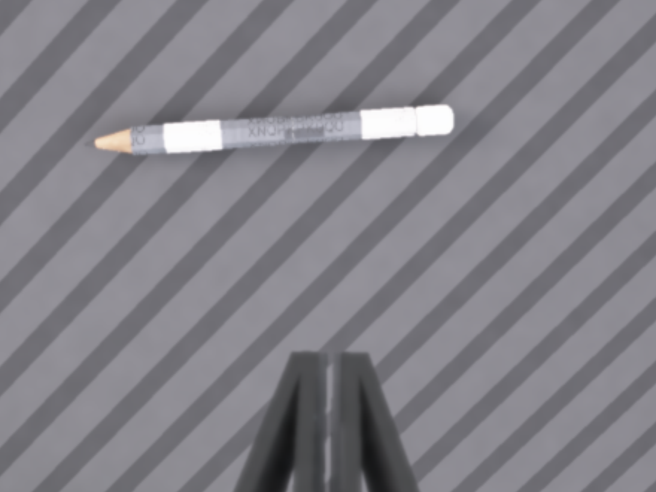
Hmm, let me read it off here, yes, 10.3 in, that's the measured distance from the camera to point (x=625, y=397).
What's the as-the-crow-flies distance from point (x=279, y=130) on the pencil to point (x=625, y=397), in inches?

5.3 in

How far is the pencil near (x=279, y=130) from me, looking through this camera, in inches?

The depth is 8.8 in.

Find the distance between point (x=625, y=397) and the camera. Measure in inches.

The depth is 10.3 in.

